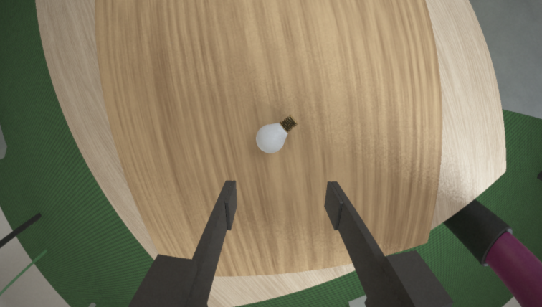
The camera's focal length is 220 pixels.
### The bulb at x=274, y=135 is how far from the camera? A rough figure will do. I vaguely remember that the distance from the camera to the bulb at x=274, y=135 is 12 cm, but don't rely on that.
Roughly 18 cm

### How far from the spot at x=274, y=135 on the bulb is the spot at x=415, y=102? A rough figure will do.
Roughly 15 cm

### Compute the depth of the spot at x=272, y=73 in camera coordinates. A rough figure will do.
Roughly 19 cm

